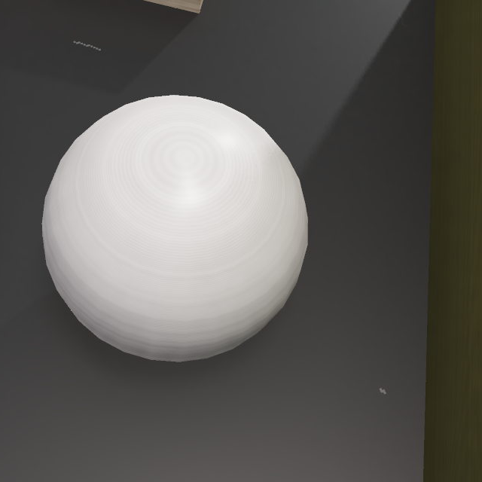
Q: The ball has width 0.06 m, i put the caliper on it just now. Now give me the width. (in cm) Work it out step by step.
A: Real size = 6.0 cm (from the question)
There's nothing to calculate: the width is 6.0 cm.
